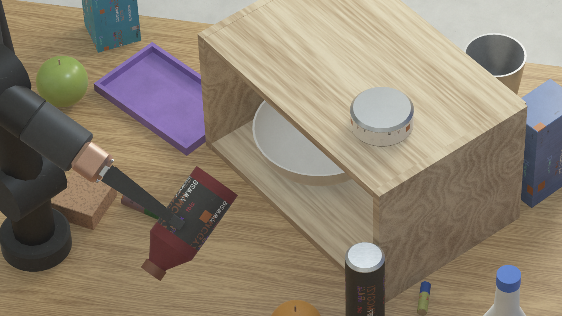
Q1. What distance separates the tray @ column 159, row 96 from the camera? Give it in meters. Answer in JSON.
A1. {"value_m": 3.4}

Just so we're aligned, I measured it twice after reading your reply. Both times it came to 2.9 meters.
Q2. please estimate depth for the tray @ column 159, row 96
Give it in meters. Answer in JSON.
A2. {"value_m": 2.9}

